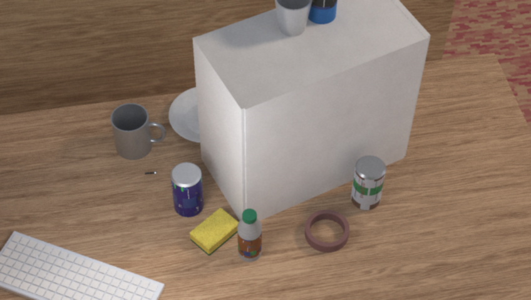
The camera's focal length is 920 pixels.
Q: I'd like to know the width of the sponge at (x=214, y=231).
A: about 0.07 metres
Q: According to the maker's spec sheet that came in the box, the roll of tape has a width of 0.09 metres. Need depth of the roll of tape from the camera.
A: about 1.87 metres
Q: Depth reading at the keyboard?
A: about 1.83 metres
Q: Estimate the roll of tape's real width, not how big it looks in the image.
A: 0.09 metres
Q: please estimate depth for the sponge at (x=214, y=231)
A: about 1.88 metres
